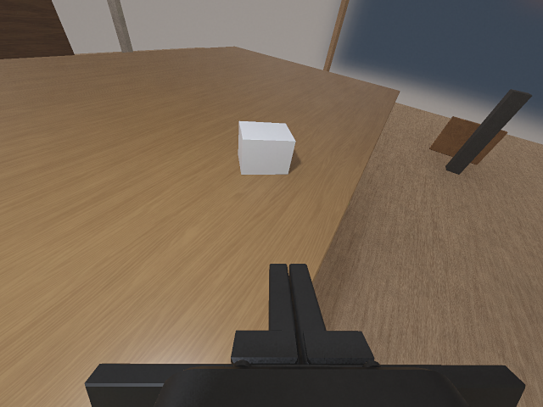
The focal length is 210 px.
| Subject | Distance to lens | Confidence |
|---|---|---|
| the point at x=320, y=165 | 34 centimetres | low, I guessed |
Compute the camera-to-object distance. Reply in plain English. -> It's 43 centimetres away.
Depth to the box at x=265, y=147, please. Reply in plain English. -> 34 centimetres from the camera.
